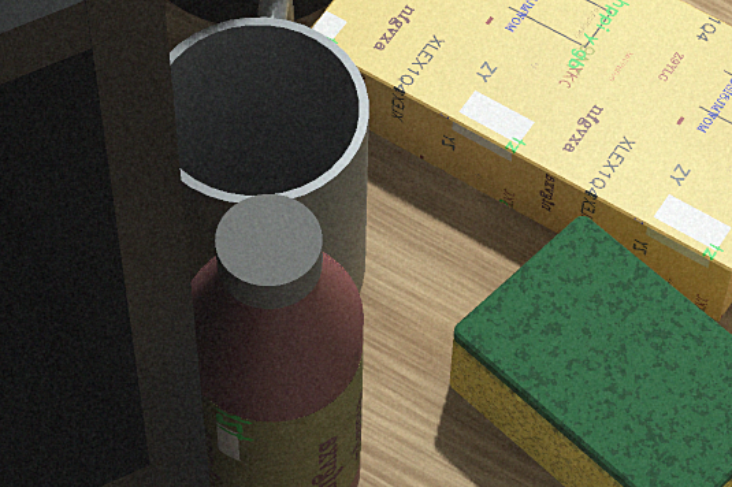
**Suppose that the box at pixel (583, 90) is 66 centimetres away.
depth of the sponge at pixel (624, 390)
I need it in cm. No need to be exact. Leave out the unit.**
61

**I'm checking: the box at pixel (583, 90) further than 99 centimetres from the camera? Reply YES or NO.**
NO

